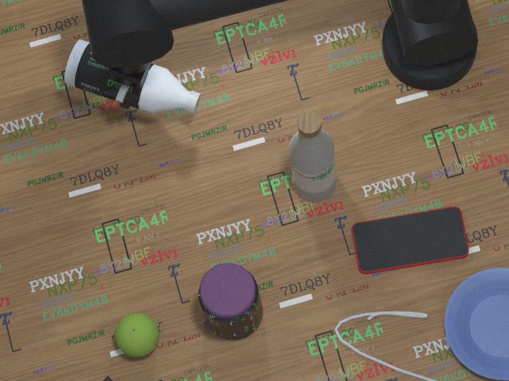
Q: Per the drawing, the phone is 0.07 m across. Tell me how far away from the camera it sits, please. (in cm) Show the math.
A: Actual size = 7.0 cm (given)
Opposite edges: (405, 214), (414, 265)
Size in the image = √((414 − 405)² + (265 − 214)²) = 52 px
Focal length ≈ 1720 px
Distance = focal length × actual size / size in the image = 1720 × 7.0 / 52 = 231.5 cm
